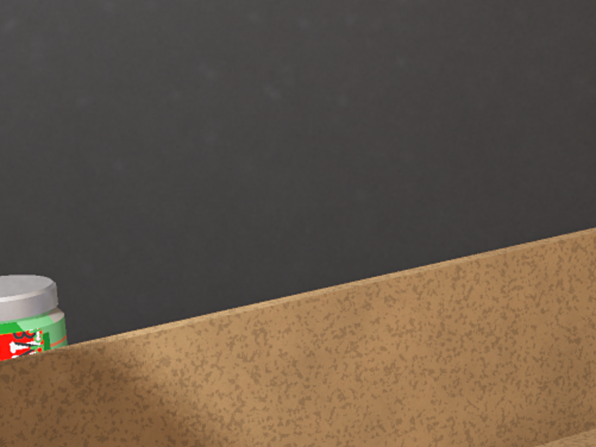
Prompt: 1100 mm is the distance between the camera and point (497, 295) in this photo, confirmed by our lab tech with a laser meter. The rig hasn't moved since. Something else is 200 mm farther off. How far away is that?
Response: 1300 mm

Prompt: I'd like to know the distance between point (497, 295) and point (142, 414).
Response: ~222 mm

